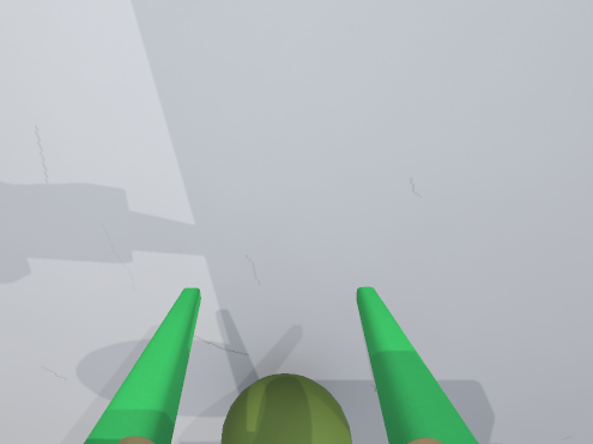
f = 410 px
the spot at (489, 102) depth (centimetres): 9.4
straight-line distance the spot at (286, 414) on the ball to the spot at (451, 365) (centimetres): 6.1
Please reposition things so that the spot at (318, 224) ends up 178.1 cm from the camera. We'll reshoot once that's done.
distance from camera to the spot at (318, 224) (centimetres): 10.8
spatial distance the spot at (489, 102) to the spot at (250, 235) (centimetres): 6.3
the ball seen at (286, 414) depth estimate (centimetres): 11
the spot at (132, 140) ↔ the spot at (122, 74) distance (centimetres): 1.4
